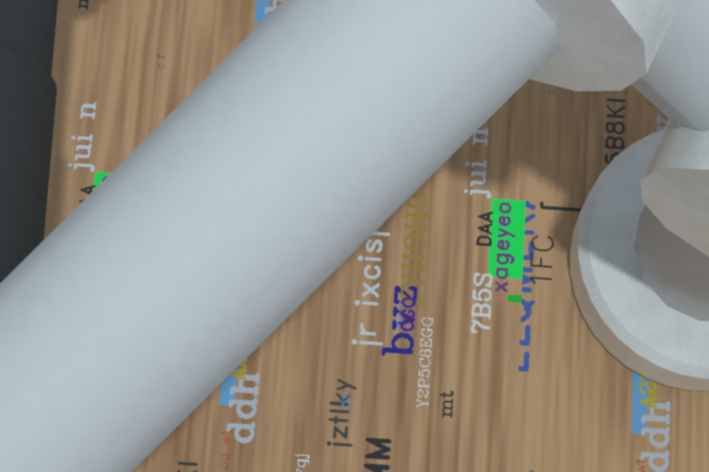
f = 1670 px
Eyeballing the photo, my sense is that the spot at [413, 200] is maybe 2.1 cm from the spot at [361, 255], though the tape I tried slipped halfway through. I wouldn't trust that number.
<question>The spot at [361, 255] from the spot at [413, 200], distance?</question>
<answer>Straight line: 3.4 cm.</answer>
